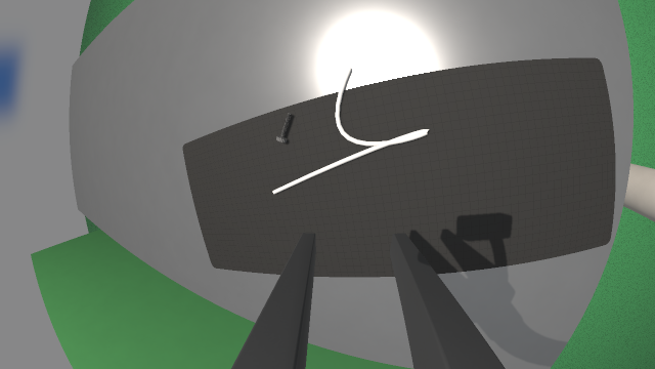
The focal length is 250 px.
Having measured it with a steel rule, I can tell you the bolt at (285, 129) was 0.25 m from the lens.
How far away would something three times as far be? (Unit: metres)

0.75 m

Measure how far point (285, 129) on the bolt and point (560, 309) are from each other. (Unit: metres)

0.37 m

